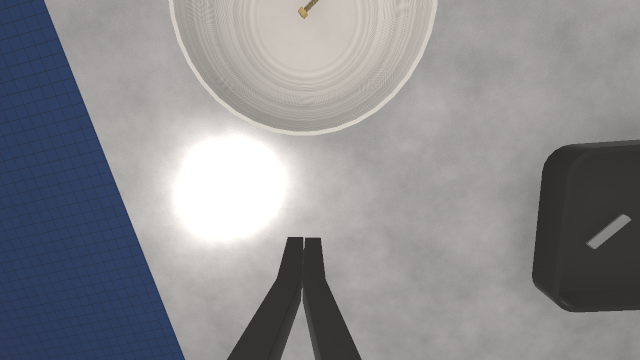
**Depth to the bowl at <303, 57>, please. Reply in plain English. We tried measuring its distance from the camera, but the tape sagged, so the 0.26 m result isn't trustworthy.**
0.23 m, roughly.

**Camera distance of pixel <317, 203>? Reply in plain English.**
Its depth is about 0.26 m.

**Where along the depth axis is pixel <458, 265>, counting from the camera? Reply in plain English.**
Somewhere near 0.27 m.

